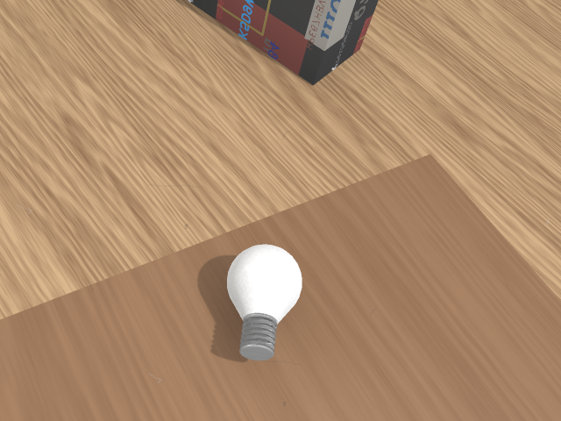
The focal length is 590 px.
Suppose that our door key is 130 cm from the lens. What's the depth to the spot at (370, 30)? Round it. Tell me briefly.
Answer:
Depth: 40 cm.
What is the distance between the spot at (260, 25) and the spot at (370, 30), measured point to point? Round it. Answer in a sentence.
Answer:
The distance is about 9 cm.
